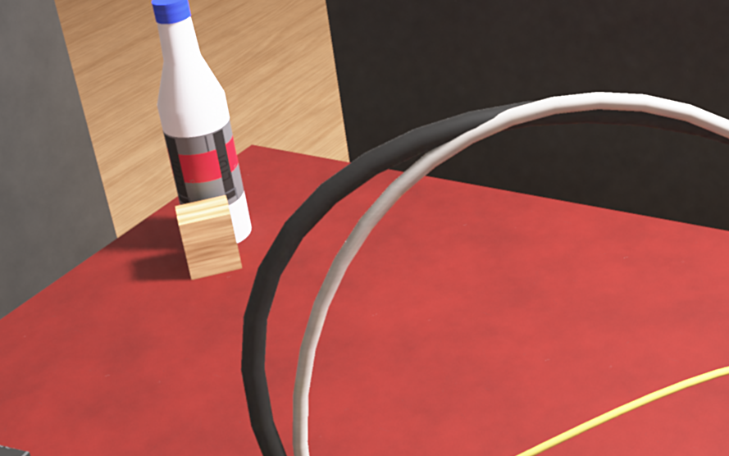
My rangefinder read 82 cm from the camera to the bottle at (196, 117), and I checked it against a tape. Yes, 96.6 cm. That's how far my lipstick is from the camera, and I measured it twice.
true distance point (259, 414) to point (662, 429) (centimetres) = 24.1
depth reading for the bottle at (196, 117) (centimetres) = 82
